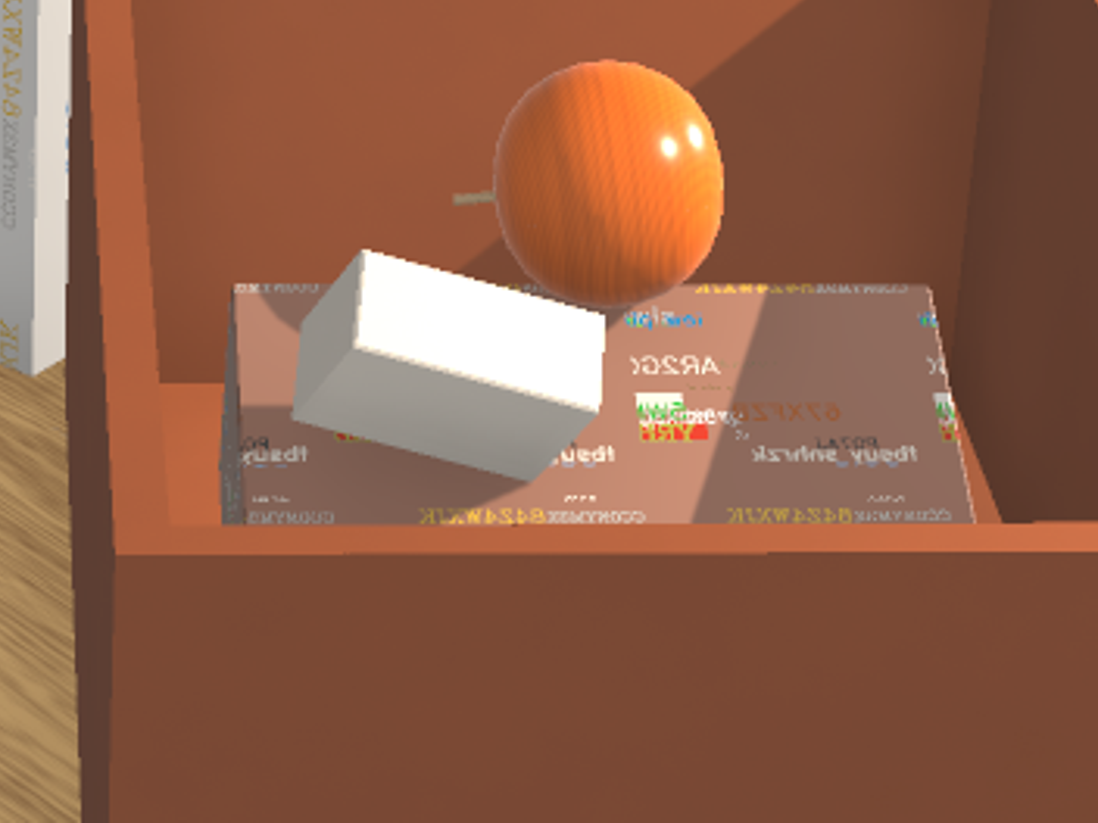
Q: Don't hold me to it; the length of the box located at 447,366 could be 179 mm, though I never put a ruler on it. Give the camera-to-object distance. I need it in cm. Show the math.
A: Physical size ≈ 7.3 cm
Endpoints: (301, 327), (596, 405)
Size in the image = √((596 − 301)² + (405 − 327)²) = 305 px
Focal length ≈ 4600 px
Depth = focal length × physical size / size in the image = 4600 × 7.3 / 305 = 110.1 cm
